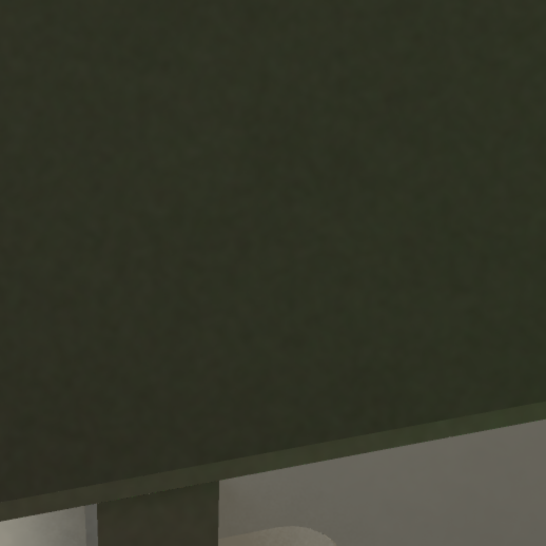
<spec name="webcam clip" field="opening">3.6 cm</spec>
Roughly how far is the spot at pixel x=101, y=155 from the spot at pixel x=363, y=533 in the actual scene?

I'd say 34.7 cm.

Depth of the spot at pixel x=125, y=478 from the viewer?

Looks like 76.4 cm.

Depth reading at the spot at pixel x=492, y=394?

Depth: 80.4 cm.

